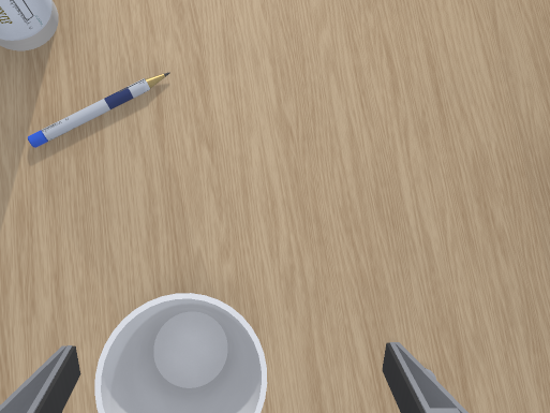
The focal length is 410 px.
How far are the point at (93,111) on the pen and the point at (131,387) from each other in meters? It's about 0.209 m.
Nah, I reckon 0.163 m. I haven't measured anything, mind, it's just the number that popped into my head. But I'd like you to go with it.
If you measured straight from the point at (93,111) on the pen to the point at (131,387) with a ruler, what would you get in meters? Roughly 0.209 m in a straight line.
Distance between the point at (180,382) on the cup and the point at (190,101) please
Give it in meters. That's roughly 0.224 m.
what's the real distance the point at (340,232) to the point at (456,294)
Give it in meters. Close to 0.11 m.
